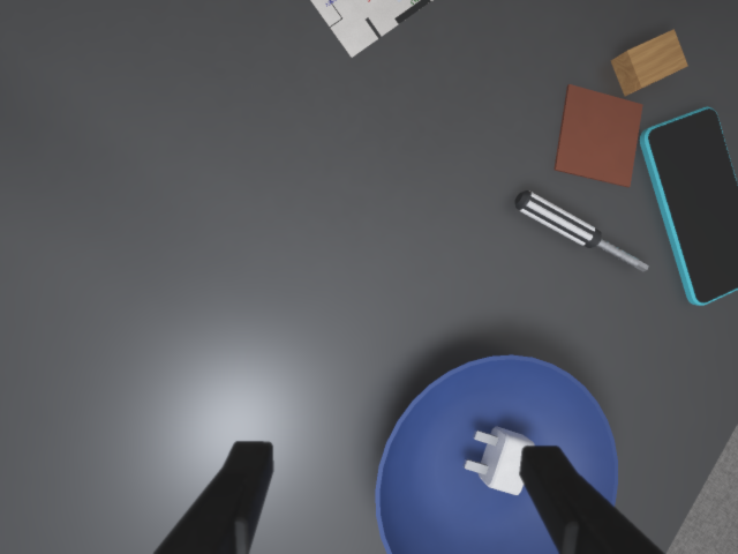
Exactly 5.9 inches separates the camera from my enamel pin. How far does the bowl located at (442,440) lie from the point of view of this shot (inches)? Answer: 13.5
